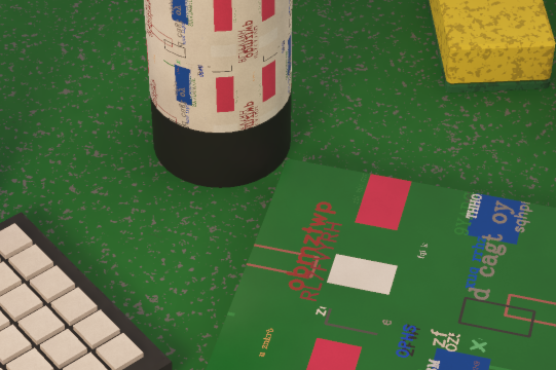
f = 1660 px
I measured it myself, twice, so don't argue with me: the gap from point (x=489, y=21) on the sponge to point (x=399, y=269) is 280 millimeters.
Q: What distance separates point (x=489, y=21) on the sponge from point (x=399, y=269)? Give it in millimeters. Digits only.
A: 280
